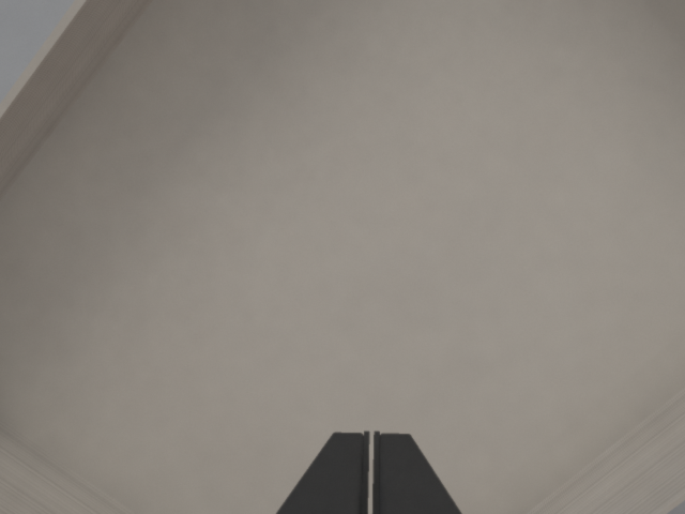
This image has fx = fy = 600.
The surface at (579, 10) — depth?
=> 7.5 in.
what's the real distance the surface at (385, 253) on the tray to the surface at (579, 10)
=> 4.1 in.
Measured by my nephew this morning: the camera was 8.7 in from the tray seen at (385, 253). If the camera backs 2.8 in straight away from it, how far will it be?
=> 11.5 in.
